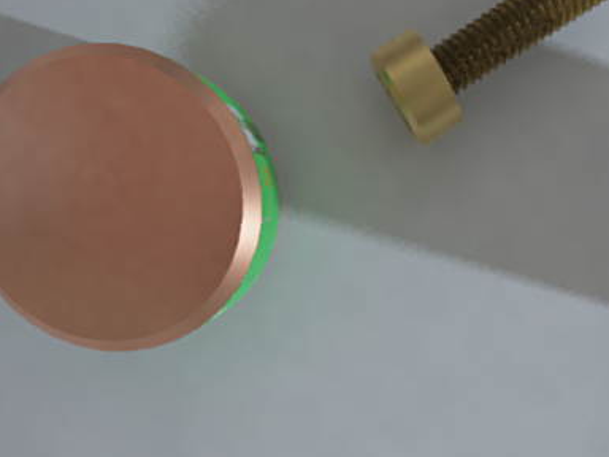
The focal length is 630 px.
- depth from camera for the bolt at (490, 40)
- Somewhere near 6.9 inches.
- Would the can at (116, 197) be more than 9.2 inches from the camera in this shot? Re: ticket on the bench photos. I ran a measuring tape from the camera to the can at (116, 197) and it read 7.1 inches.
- no
